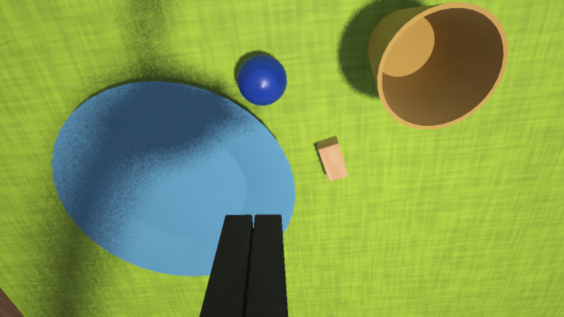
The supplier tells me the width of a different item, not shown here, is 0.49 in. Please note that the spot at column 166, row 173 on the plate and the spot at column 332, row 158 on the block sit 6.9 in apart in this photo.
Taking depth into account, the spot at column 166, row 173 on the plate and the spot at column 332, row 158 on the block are 6.9 in apart.
